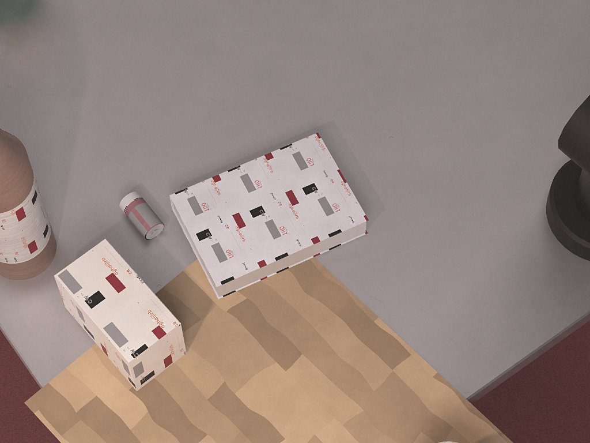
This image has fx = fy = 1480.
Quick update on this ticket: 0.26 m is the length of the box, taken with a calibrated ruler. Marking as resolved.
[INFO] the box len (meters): 0.26
